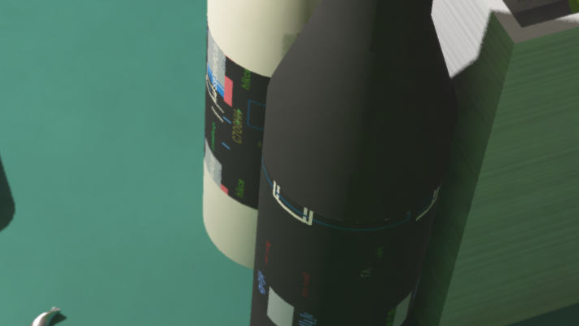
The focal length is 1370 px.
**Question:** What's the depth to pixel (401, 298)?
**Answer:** The depth is 18.9 in.

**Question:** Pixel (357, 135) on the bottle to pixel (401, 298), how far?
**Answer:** My estimate is 3.7 in.

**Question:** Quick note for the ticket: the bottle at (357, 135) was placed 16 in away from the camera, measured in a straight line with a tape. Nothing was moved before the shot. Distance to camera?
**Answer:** The stated value is 16 in.

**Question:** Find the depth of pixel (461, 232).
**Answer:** That's 19 in.

